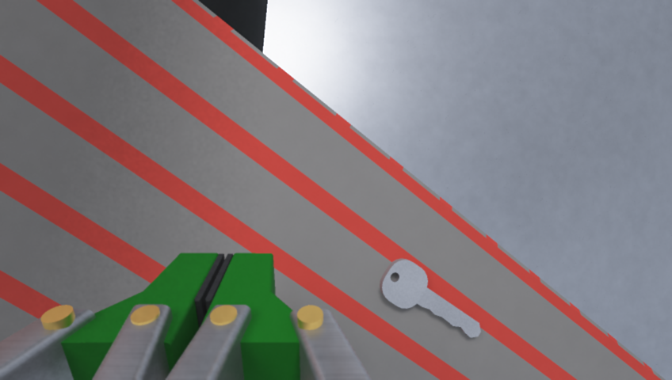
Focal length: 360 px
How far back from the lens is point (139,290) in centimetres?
13.1cm.

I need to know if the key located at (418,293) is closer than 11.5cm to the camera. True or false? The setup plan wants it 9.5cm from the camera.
False.

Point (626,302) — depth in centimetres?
110.6cm.

